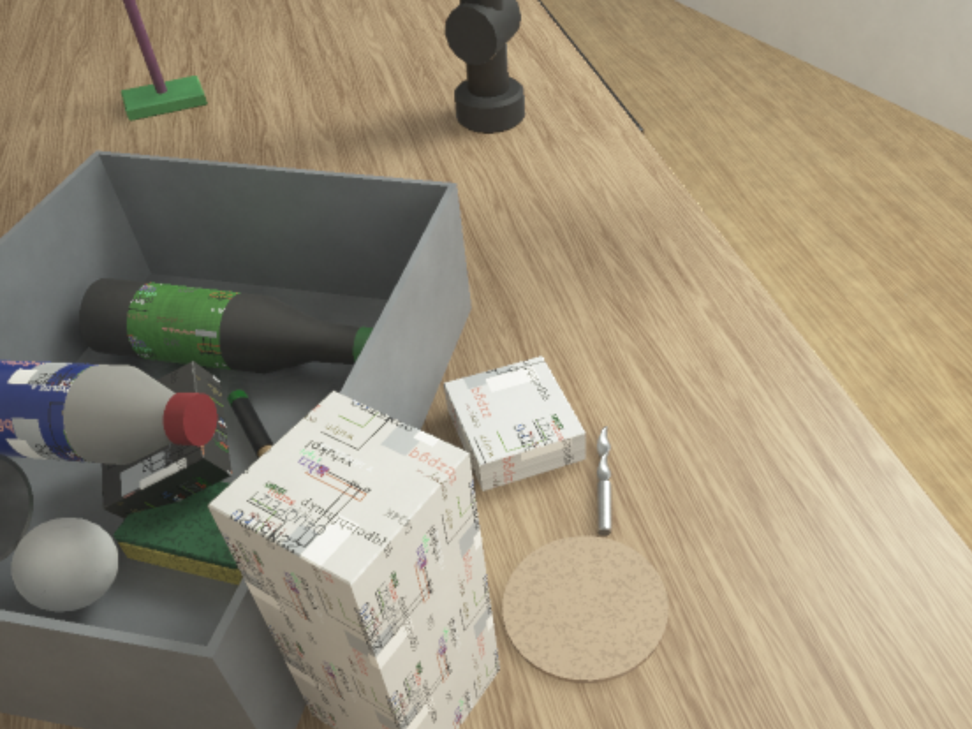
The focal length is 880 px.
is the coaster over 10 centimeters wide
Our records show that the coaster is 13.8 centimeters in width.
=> yep
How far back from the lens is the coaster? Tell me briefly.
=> The z-distance from the camera to the coaster is 73.2 centimeters.
